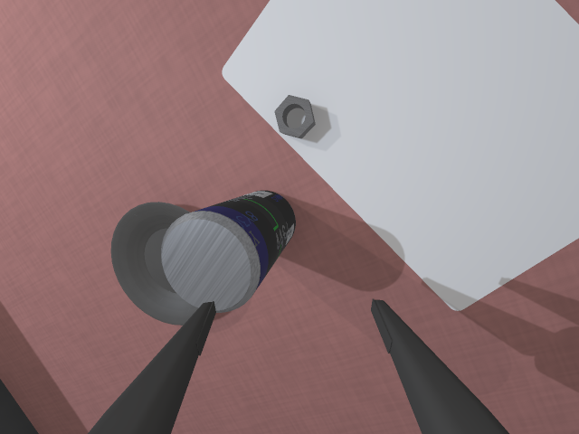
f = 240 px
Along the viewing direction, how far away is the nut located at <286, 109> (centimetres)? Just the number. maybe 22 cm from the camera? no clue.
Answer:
21.8
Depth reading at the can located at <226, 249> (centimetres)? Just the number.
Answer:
13.6
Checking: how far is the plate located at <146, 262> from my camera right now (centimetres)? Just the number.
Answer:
30
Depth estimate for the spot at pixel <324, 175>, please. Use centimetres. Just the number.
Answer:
23.5
